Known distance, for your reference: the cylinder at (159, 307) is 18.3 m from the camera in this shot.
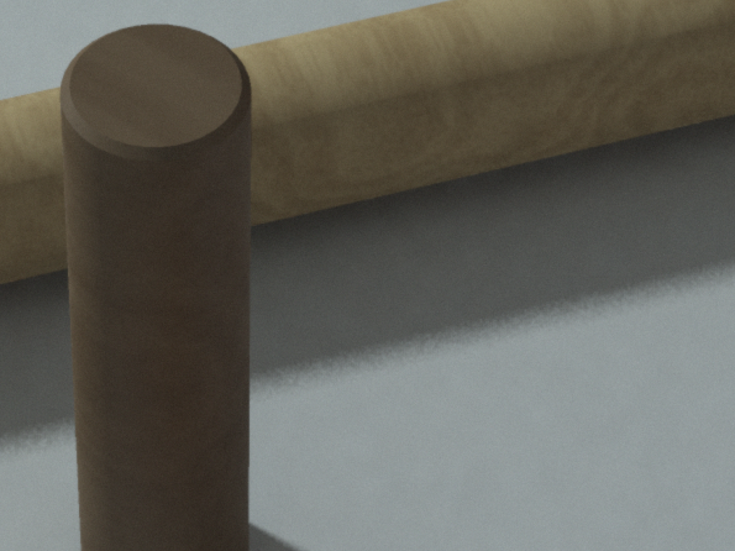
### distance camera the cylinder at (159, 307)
About 18.3 in, going by the photo. Is 18.3 m a typo?

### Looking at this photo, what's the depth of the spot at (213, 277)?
About 18.3 in.

